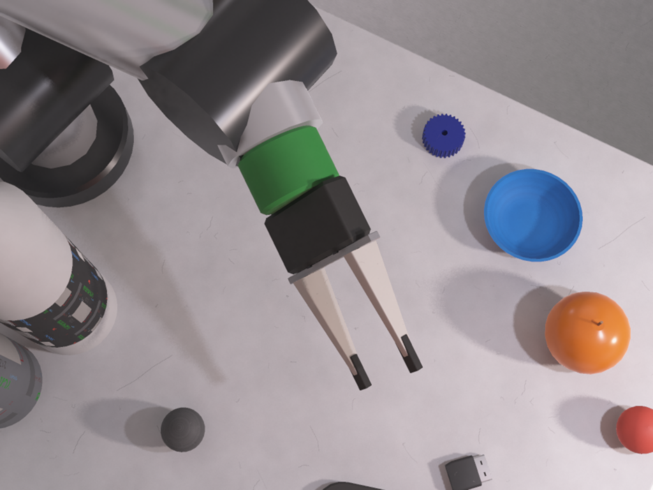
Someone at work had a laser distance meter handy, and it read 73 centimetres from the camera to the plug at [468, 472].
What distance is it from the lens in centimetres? 73 centimetres.
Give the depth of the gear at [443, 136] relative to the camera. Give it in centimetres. 81 centimetres.
